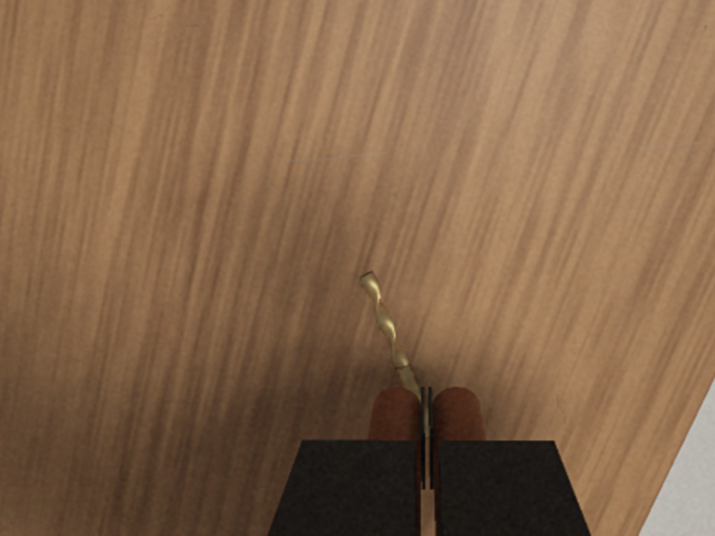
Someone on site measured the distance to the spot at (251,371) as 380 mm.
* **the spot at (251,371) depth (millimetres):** 380
